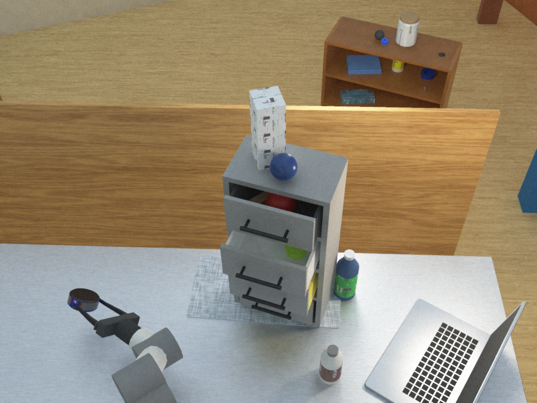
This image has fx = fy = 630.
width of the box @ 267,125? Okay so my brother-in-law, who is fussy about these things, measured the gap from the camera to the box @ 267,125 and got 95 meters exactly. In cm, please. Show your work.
95 meters can't be right, so I'll go by the picture.
Depth: about 145.6 cm
Endpoints: (251, 129), (285, 127)
Span in pixels = sqrt((285 - 251)^2 + (129 - 127)^2) = 34 px
Real span = depth * span in pixels / focal length = 145.6 * 34 / 630 = 7.9 cm
